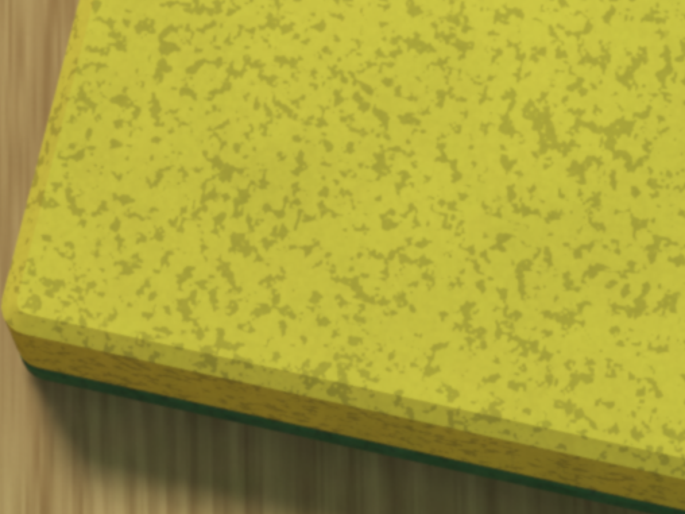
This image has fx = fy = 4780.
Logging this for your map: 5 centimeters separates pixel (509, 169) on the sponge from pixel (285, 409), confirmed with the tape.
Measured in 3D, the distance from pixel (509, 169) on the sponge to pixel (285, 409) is 5 centimeters.
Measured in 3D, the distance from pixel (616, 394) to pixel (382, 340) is 4 centimeters.
